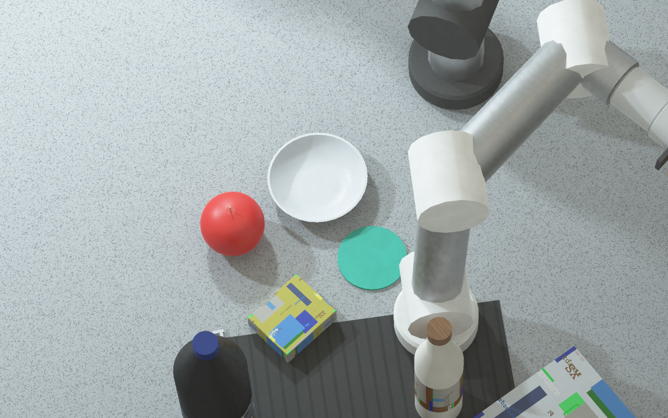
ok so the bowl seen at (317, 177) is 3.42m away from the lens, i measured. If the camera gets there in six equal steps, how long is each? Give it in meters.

It works out to 0.57m.

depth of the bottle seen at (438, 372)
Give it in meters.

The camera is 3.13m from the bottle seen at (438, 372).

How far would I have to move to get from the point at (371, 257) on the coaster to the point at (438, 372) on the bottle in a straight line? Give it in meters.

Straight line: 0.28m.

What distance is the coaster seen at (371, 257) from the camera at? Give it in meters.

The camera is 3.37m from the coaster seen at (371, 257).

